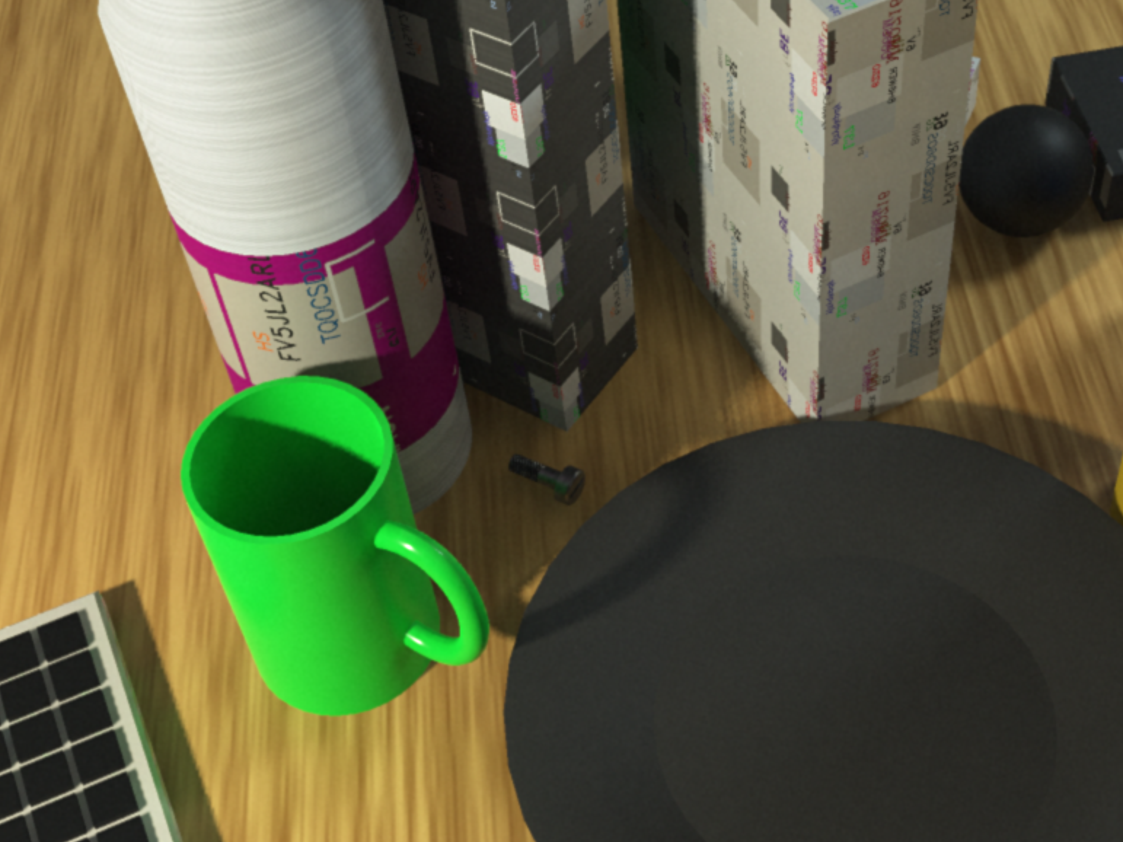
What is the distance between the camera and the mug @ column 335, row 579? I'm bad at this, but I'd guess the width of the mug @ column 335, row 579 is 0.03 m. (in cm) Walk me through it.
Actual span: about 6.9 cm
Edge pixels: (224, 589), (409, 502)
Span in pixels = sqrt((409 - 224)^2 + (589 - 502)^2) = 204 px
Focal length: about 1760 px
Distance from the camera = focal length * actual span / span in pixels = 1760 * 6.9 / 204 = 59.5 cm
